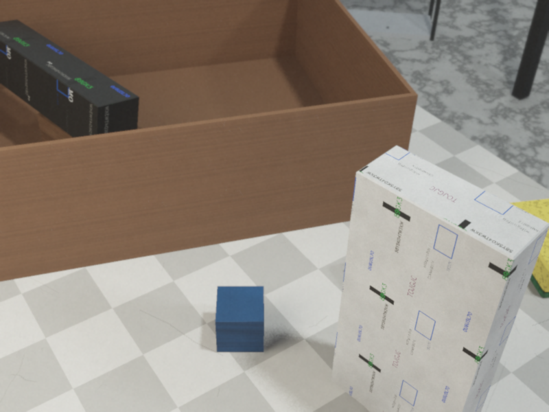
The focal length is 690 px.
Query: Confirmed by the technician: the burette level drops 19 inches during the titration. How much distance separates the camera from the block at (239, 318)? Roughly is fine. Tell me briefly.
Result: The camera is 19 inches from the block at (239, 318).
